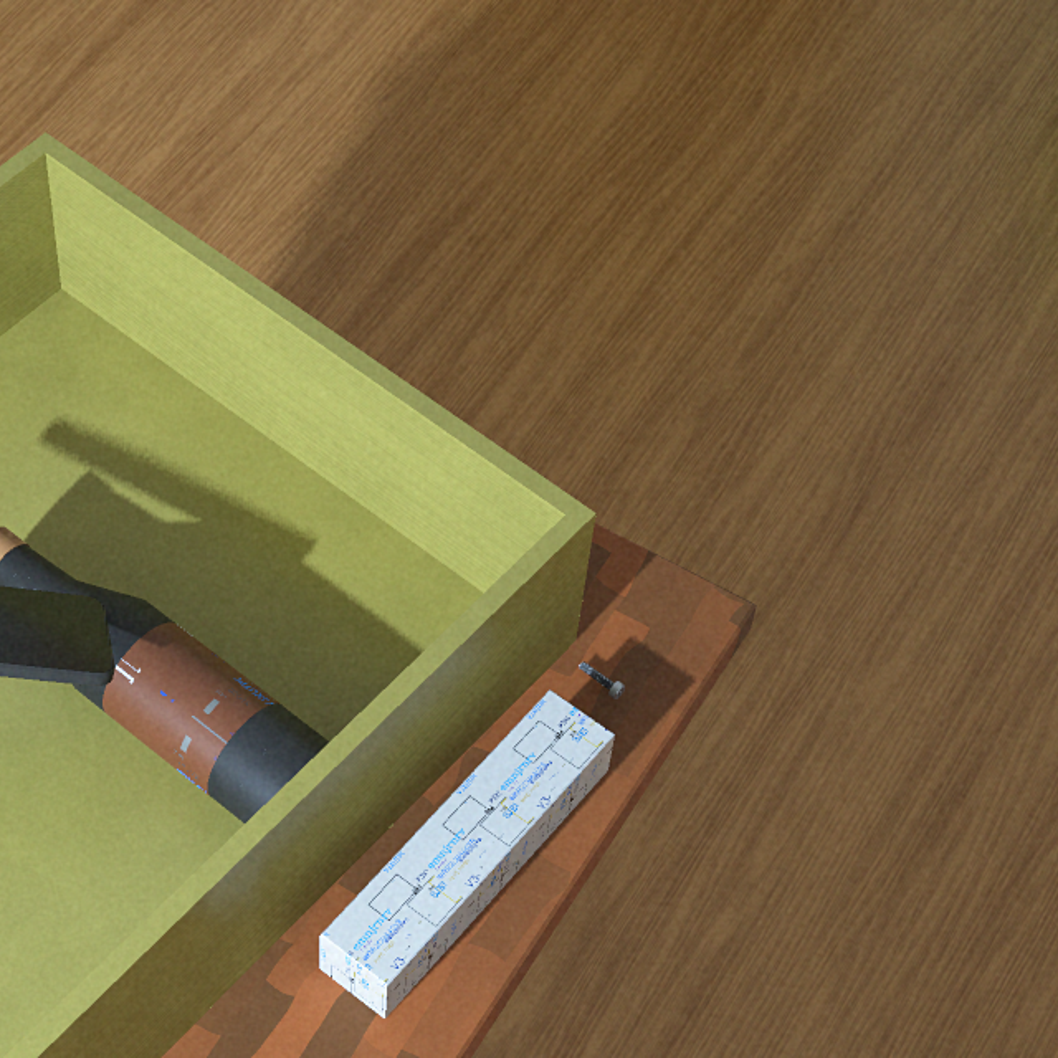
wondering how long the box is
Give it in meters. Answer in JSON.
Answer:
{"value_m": 0.19}
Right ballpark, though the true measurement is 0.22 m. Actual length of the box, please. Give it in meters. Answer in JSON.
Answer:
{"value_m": 0.22}
